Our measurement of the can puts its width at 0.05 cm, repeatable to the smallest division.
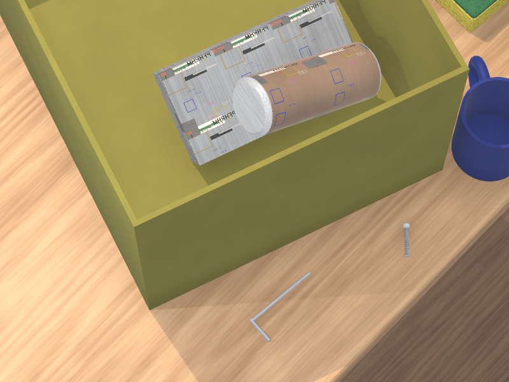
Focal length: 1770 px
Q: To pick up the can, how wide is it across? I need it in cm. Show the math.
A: 0.05 cm can't be right, so I'll go by the picture.
Depth ≈ 154.6 cm
Endpoints: (297, 59), (316, 116)
Apparent span = sqrt((316 - 297)^2 + (116 - 59)^2) = 60 px
Physical span = depth * apparent span / focal length = 154.6 * 60 / 1770 = 5.2 cm
